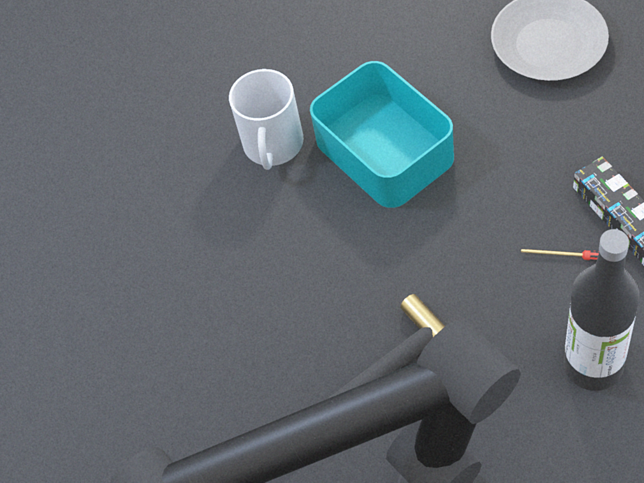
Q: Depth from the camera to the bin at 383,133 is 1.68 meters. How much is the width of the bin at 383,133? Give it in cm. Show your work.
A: Depth ≈ 168.0 cm (your figure)
Edge pixels: (332, 85), (434, 179)
Size in pixels = sqrt((434 - 332)^2 + (179 - 85)^2) = 139 px
Focal length ≈ 1180 px
Actual size = depth * size in pixels / focal length = 168.0 * 139 / 1180 = 19.8 cm
